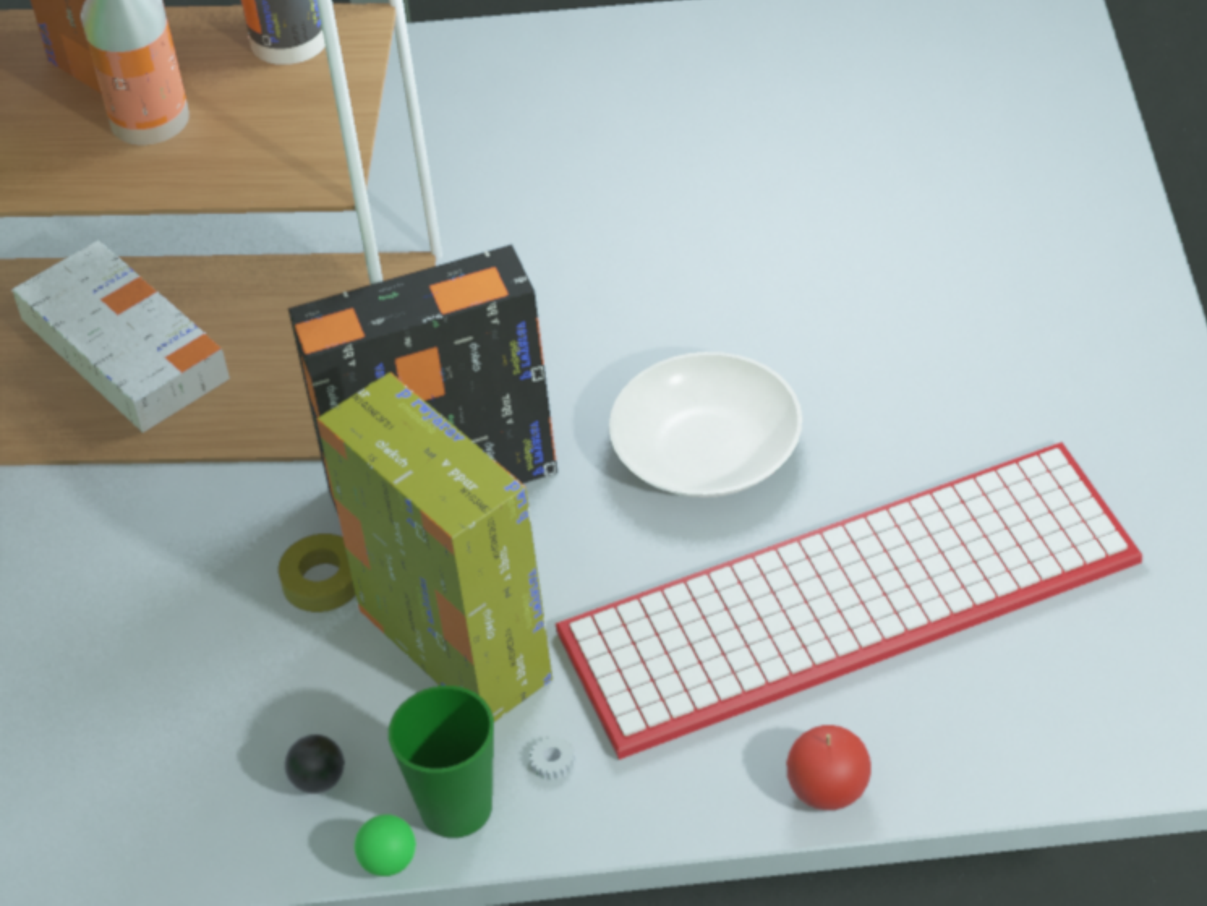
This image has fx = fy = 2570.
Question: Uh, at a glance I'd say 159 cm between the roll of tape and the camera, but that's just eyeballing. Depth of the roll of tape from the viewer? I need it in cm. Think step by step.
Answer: True size ≈ 5.4 cm
Edge pixels: (280, 581), (349, 566)
Size in pixels = √((349 - 280)² + (581 - 566)²) = 71 px
Distance from the camera = focal length × true size / size in pixels = 2570 × 5.4 / 71 = 195.5 cm
